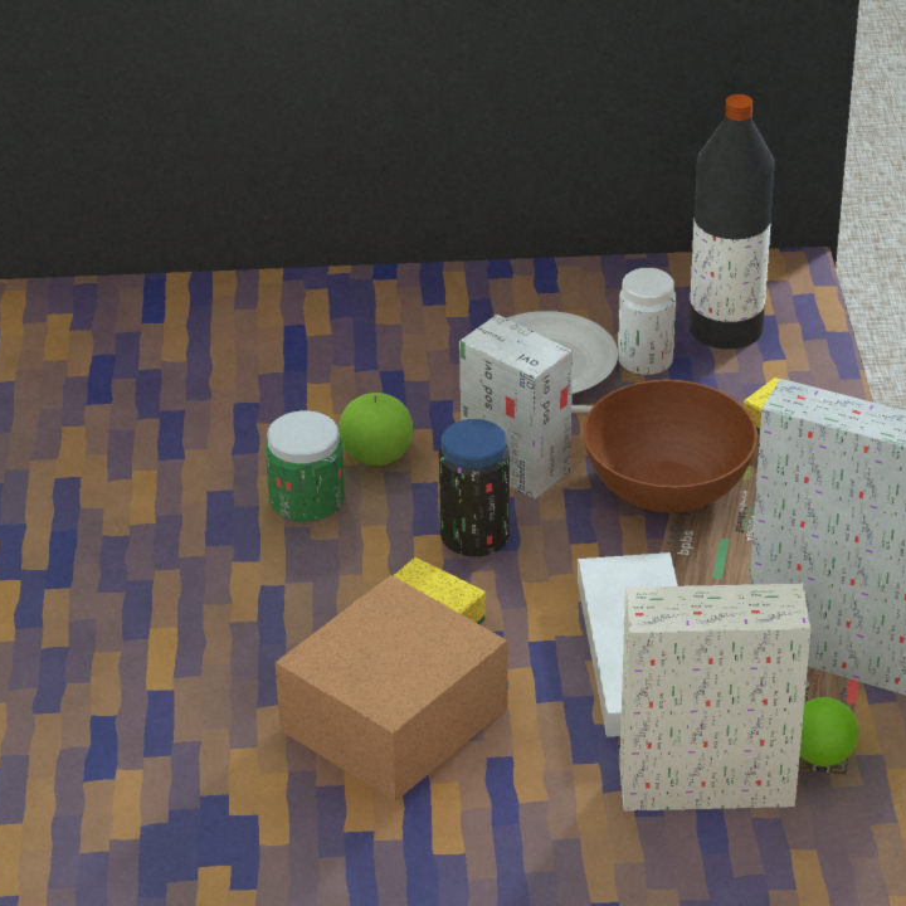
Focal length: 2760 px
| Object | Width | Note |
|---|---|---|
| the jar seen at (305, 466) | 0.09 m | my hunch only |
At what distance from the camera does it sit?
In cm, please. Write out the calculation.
True size: about 8.0 cm
Endpoints: (267, 468), (343, 464)
Apparent size = sqrt((343 - 267)^2 + (468 - 464)^2) = 76 px
Distance from the camera = focal length * true size / apparent size = 2760 * 8.0 / 76 = 290.5 cm
